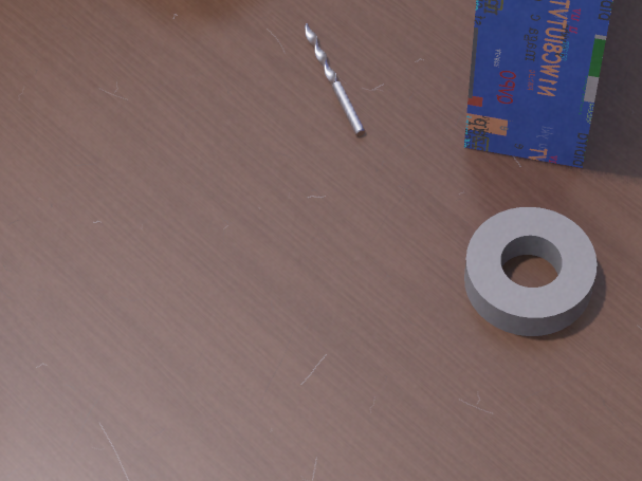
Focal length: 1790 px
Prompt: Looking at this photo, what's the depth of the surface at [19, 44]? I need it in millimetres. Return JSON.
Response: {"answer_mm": 1037}

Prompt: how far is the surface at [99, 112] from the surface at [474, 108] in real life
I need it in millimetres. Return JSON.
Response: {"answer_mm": 212}

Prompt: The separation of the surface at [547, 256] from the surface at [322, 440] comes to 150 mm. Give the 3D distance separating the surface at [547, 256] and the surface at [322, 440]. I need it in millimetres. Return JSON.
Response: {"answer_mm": 150}

